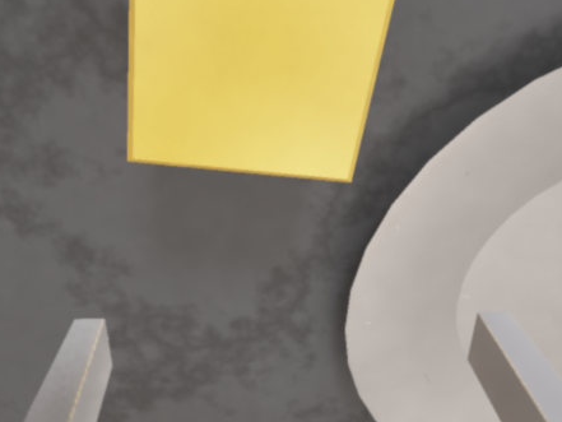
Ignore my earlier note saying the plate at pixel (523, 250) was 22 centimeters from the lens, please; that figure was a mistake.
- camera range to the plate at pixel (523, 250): 21 centimeters.
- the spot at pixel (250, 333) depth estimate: 23 centimeters.
